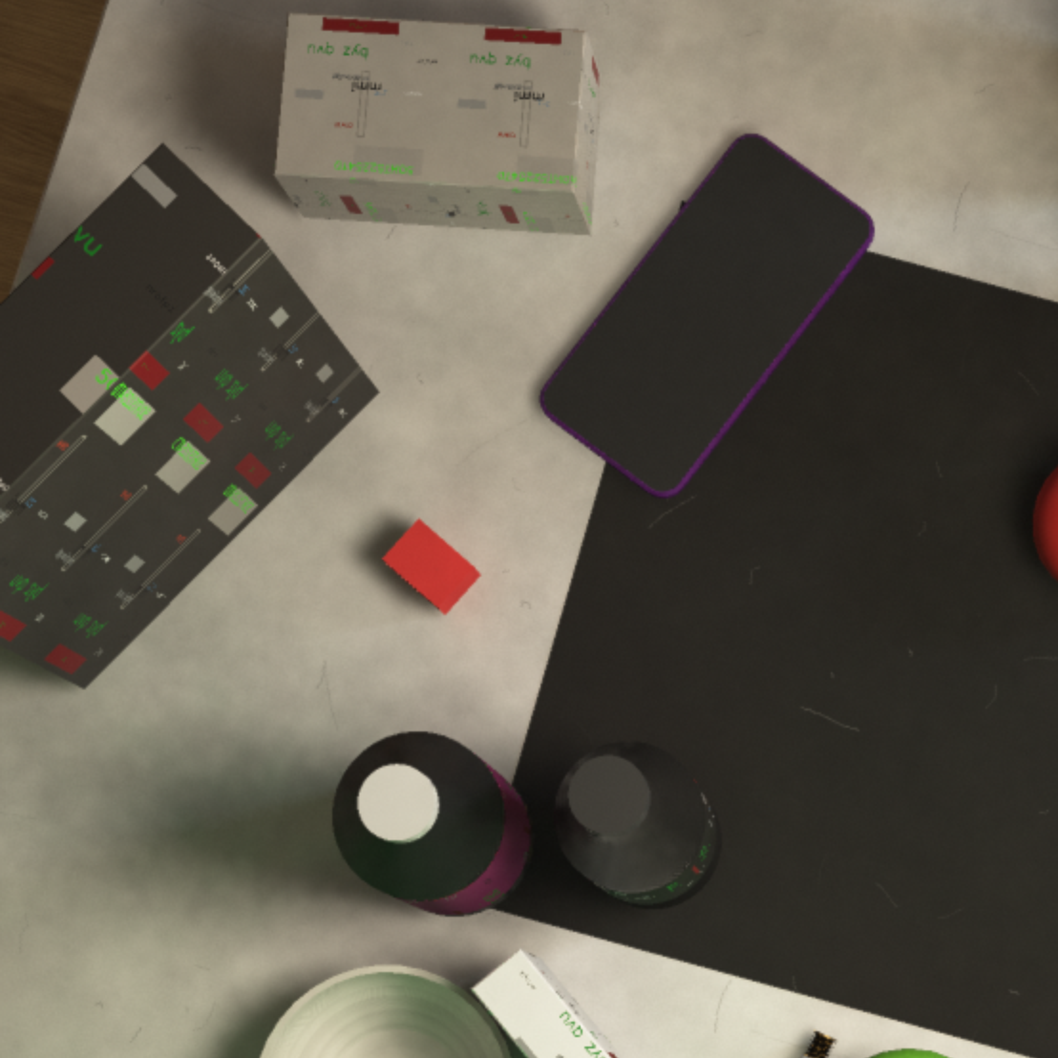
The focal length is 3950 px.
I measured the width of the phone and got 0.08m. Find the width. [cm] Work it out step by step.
Actual size = 8.0 cm (your figure)
Answer: 8.0 cm
